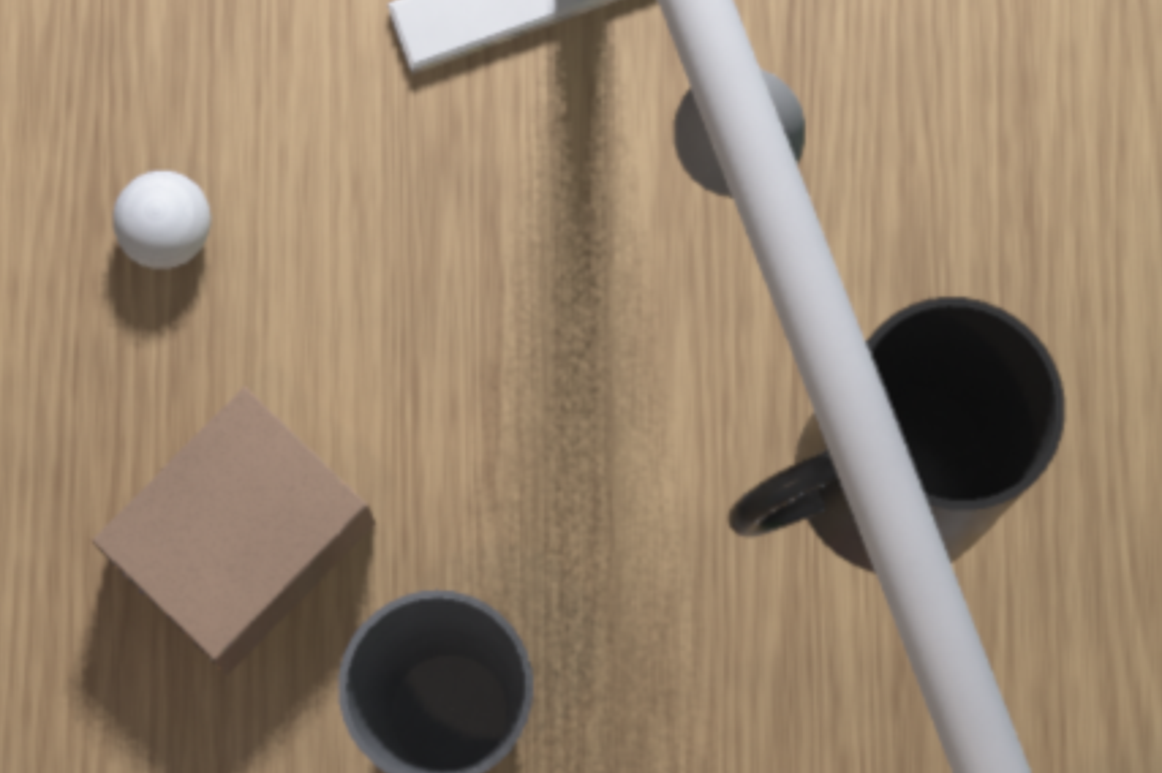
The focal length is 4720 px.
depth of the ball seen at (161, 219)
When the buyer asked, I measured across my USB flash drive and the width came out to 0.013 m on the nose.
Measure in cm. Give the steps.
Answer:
Actual size ≈ 3.8 cm
Endpoints: (128, 253), (195, 186)
Apparent size = √((195 - 128)² + (253 - 186)²) = 95 px
Distance = focal length × actual size / apparent size = 4720 × 3.8 / 95 = 188.8 cm
